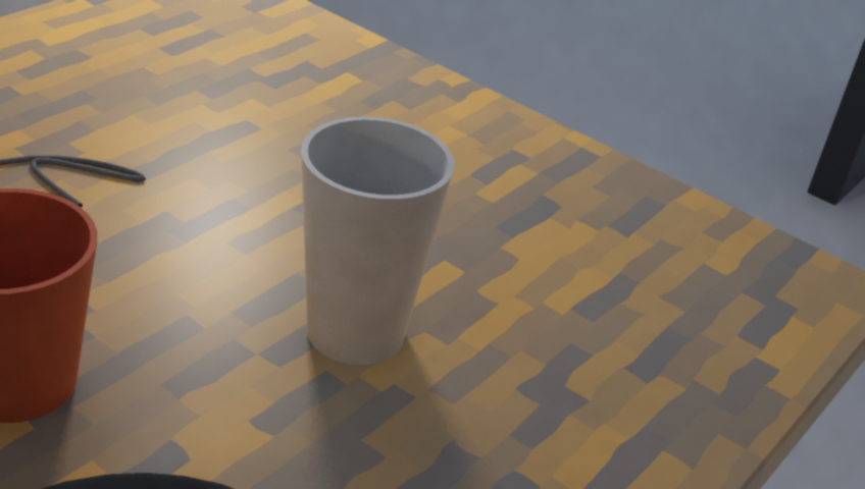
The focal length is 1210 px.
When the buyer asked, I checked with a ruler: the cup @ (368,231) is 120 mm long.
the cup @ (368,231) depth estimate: 540 mm.
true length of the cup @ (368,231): 120 mm.
